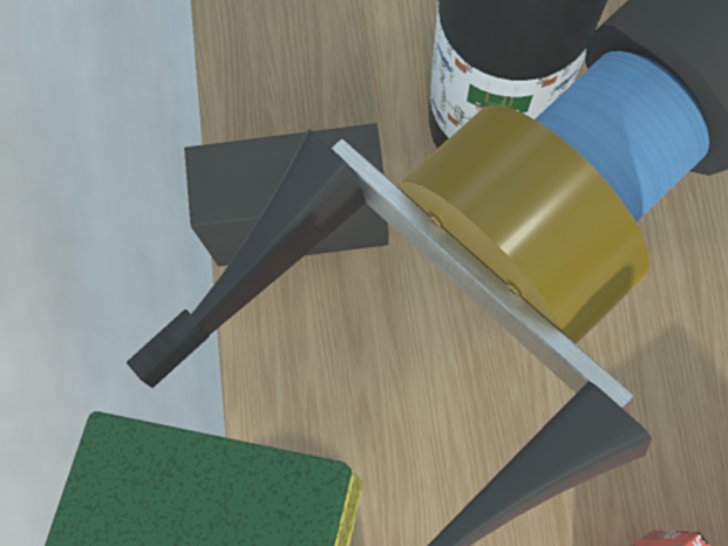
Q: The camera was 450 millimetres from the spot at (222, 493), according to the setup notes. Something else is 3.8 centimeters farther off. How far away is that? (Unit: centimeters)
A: 48.8 centimeters
